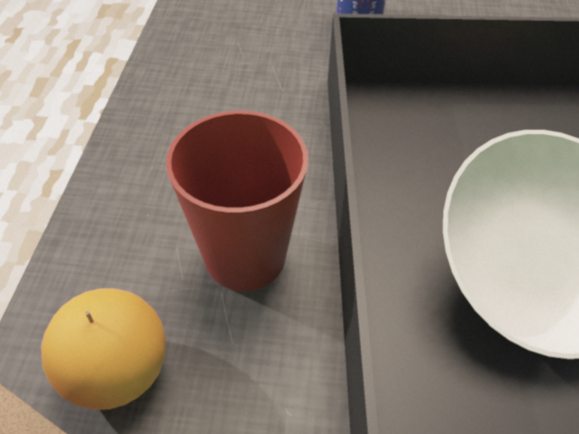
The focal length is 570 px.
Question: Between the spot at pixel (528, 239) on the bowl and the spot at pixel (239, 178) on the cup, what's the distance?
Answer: 21.7 centimetres

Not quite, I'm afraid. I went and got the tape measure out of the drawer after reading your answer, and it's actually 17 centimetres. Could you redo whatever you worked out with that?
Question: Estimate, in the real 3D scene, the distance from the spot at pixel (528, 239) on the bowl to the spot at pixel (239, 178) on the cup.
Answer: 17 centimetres

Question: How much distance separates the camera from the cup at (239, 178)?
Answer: 33 centimetres

